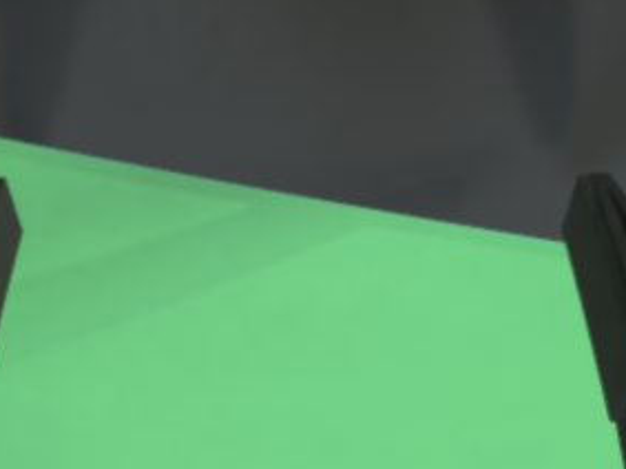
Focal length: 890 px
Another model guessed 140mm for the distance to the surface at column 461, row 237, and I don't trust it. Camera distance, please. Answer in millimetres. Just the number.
179
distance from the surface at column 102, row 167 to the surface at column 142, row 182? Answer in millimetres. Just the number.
8
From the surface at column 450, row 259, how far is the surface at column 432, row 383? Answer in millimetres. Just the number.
49
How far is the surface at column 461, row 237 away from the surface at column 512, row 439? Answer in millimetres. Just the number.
92
